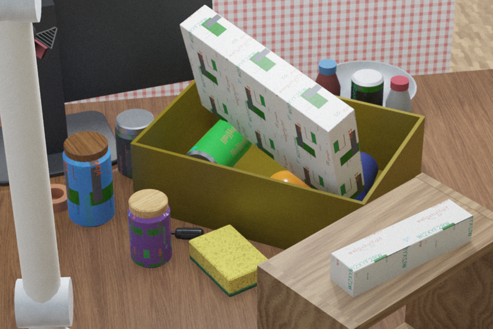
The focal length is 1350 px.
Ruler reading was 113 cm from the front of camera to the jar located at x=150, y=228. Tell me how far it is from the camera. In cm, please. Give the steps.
Distance from the camera = 113.0 cm (from the question)
So the depth is 113.0 cm.
